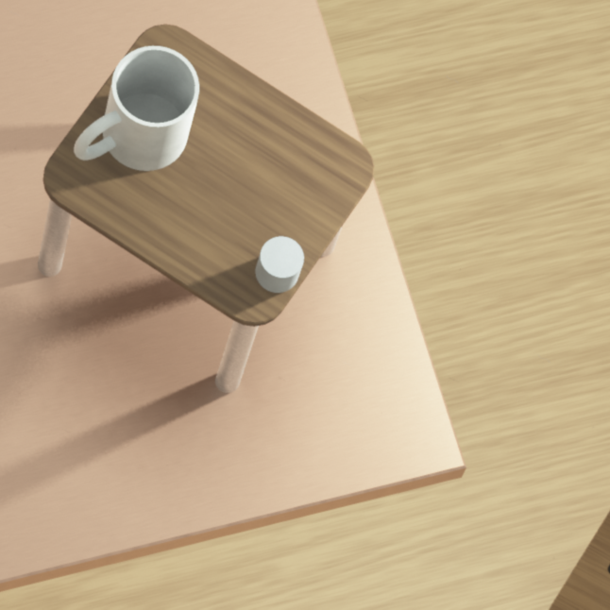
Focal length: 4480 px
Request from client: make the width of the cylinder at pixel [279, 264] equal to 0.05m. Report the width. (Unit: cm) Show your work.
Distance from the camera ≈ 343.1 cm
Opposite edges: (259, 257), (300, 271)
Span in the image = √((300 - 259)² + (271 - 257)²) = 43 px
Real span = distance from the camera · span in the image / focal length = 343.1 · 43 / 4480 = 3.3 cm
